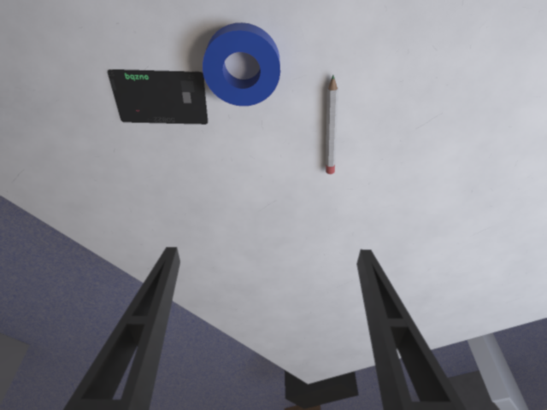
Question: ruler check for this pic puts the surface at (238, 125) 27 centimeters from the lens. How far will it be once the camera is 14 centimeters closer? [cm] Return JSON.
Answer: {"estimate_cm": 13}

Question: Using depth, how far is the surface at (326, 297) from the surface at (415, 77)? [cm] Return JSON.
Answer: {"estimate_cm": 26}

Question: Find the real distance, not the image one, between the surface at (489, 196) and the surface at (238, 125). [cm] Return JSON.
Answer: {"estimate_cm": 22}

